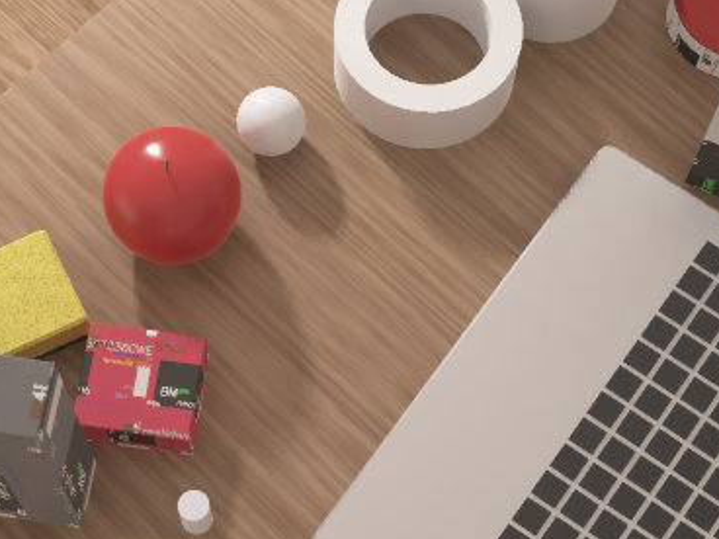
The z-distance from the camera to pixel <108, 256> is 106.2 cm.
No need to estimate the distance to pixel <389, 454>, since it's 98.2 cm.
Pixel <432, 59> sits 108.8 cm from the camera.
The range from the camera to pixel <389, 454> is 98.2 cm.
